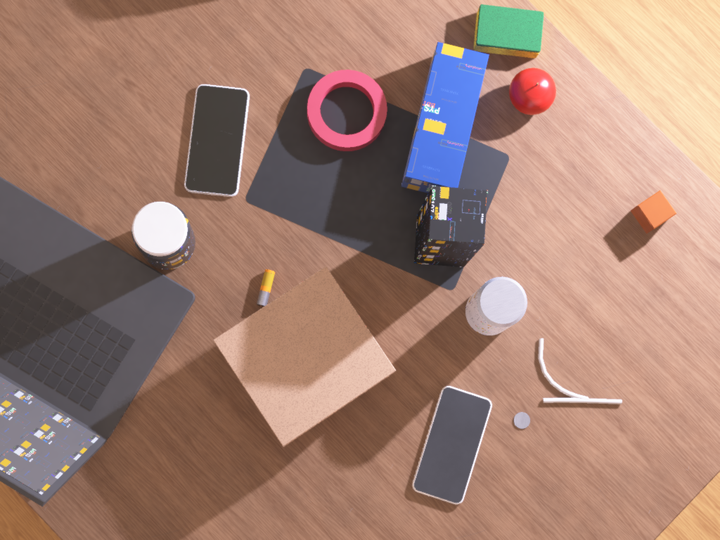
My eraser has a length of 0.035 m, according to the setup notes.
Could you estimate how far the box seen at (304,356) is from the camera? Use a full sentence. The camera is separated from the box seen at (304,356) by 1.71 m.
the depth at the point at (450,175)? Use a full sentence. The distance between the lens and the point at (450,175) is 1.78 m.
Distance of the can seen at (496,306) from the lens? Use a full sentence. The can seen at (496,306) is at a depth of 1.7 m.
